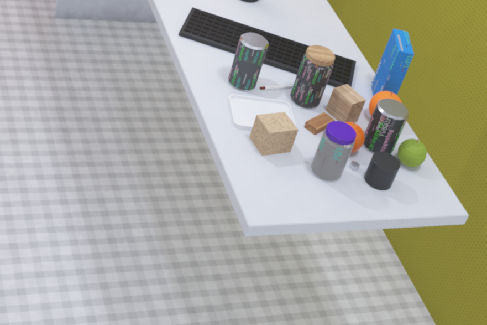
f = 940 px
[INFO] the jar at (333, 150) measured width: 0.07 m
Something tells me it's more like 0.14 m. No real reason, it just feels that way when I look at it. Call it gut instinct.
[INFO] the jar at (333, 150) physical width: 0.07 m
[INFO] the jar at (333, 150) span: 0.13 m
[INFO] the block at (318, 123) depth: 2.09 m
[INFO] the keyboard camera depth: 2.29 m
